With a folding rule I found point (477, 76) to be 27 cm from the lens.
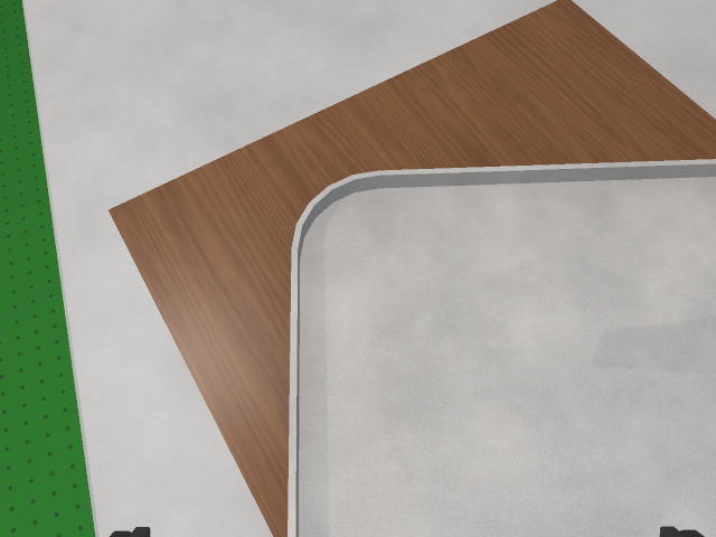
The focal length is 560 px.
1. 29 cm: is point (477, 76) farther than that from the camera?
no
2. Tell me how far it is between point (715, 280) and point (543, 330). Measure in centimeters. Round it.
about 7 cm
